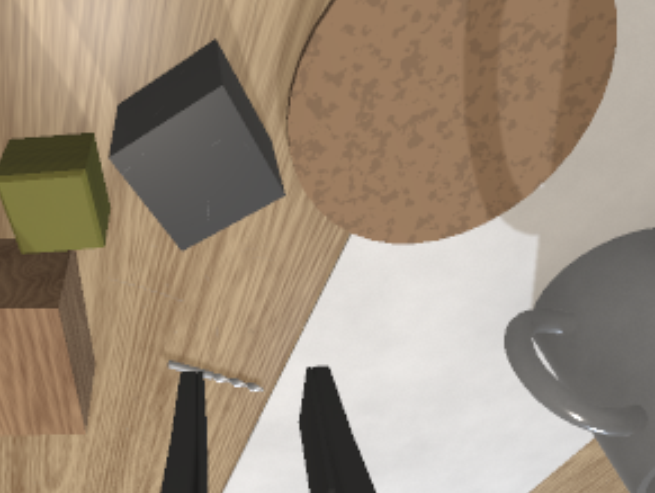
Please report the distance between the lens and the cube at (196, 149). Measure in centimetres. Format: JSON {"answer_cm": 16.3}
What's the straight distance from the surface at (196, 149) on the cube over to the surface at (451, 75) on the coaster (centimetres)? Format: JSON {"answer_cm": 8.7}
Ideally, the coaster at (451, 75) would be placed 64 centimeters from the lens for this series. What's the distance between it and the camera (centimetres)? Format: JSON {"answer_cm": 20.3}
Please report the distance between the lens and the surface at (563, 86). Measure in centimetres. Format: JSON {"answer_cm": 21.4}
